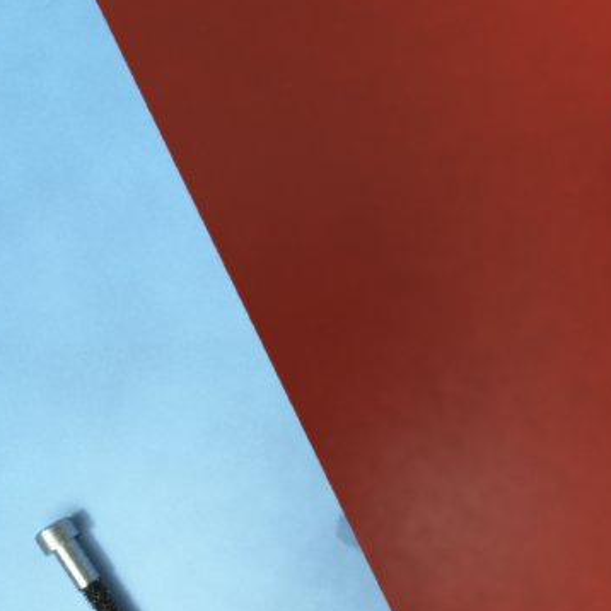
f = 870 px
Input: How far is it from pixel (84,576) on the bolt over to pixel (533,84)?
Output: 1.03 m
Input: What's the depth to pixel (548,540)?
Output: 1.056 m
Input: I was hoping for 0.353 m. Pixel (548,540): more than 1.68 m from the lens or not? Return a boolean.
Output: False
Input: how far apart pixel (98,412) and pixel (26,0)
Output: 0.104 m
